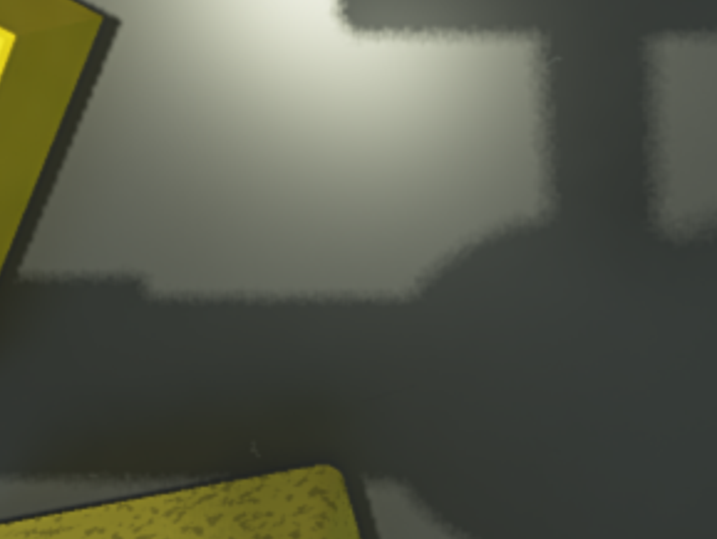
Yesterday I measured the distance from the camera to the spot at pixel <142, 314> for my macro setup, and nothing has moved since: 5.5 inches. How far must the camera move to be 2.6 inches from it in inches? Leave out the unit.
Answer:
2.9
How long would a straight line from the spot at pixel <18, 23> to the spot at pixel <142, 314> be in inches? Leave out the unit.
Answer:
2
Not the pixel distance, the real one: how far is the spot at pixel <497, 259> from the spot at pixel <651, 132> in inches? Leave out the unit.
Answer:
1.1
